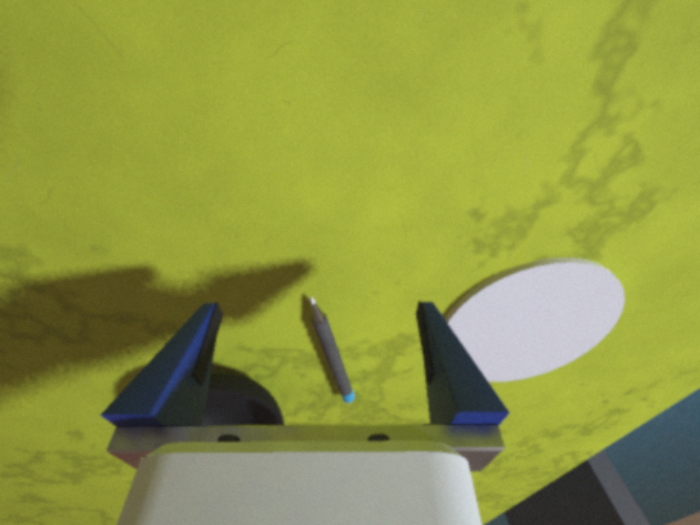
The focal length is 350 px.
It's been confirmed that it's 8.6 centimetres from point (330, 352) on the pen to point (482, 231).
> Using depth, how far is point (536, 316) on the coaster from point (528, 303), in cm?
1.2 cm
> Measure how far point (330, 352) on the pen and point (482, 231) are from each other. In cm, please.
8.6 cm
